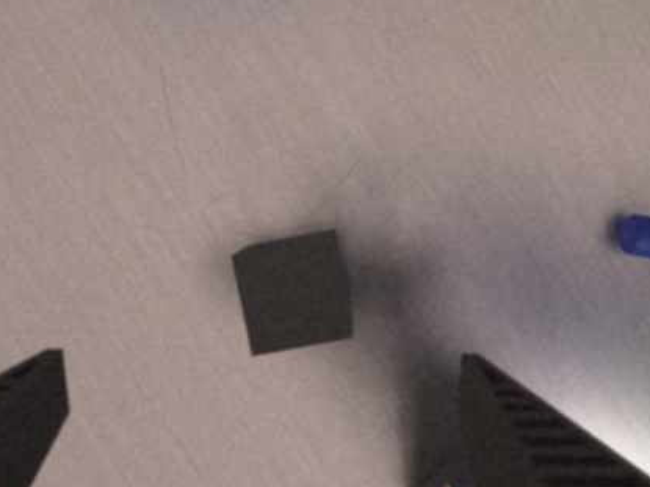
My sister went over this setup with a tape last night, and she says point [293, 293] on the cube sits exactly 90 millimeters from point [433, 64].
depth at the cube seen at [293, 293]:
201 millimeters.
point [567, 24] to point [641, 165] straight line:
53 millimeters.
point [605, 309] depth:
229 millimeters.
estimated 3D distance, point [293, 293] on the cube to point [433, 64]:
90 millimeters.
